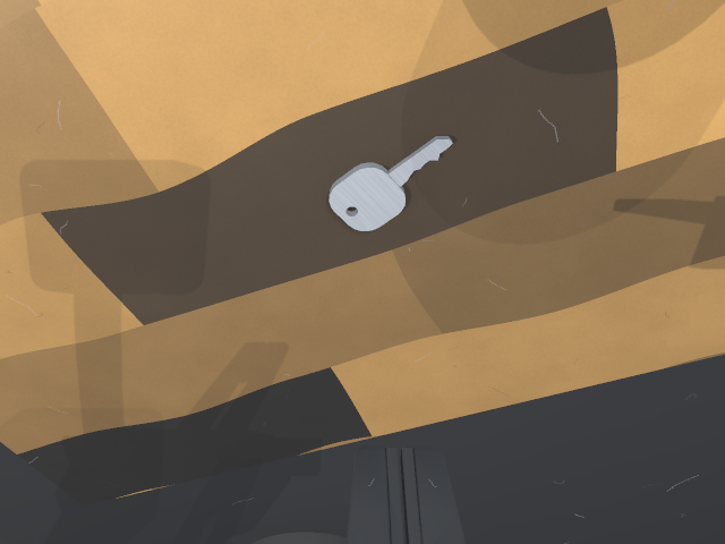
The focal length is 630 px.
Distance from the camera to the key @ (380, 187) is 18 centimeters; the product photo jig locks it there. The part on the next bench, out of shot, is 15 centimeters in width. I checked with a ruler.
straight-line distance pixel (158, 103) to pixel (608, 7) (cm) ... 11.4
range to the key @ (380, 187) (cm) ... 18
